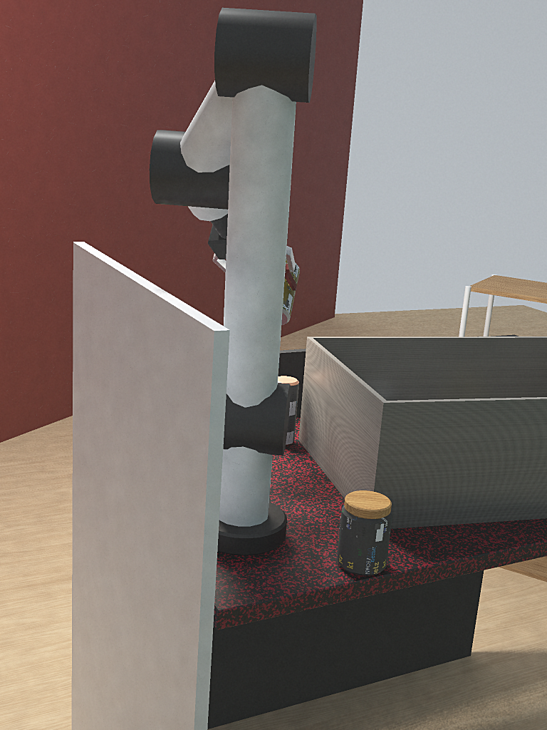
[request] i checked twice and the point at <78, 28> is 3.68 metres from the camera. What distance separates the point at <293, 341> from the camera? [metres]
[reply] Around 5.81 metres
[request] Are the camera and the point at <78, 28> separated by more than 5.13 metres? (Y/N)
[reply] N
